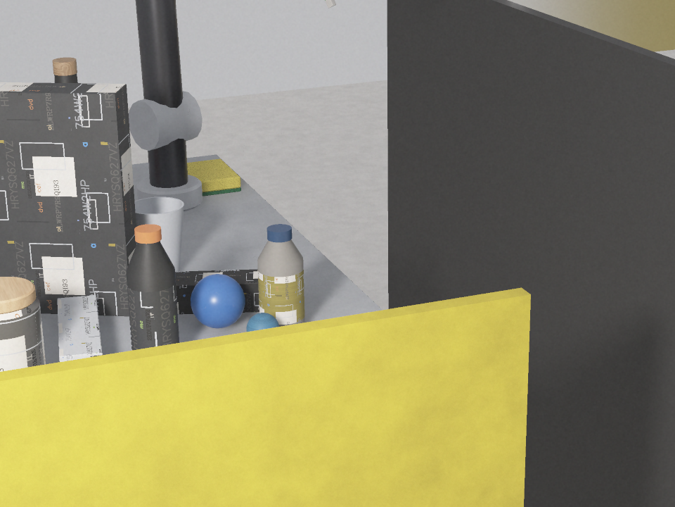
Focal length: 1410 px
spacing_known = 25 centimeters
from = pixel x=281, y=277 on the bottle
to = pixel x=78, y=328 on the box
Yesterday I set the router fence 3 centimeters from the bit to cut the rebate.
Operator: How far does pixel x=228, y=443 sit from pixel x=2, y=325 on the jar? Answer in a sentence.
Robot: A string stretched from pixel x=2, y=325 on the jar to pixel x=228, y=443 would measure 31 centimeters.
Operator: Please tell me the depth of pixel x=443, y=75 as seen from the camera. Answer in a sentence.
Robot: Measured from the camera, pixel x=443, y=75 is 234 centimeters away.
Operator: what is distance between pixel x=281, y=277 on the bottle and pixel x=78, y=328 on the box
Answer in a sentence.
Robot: In the real scene, pixel x=281, y=277 on the bottle and pixel x=78, y=328 on the box are separated by 25 centimeters, point to point.
